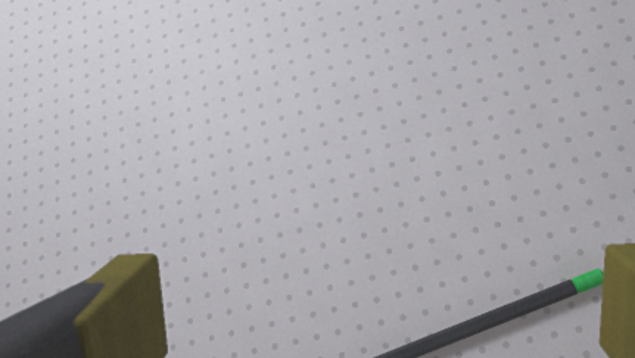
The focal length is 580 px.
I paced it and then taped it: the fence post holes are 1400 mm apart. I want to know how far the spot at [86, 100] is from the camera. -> 371 mm
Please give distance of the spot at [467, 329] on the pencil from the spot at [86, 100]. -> 263 mm
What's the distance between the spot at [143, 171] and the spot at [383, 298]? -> 157 mm
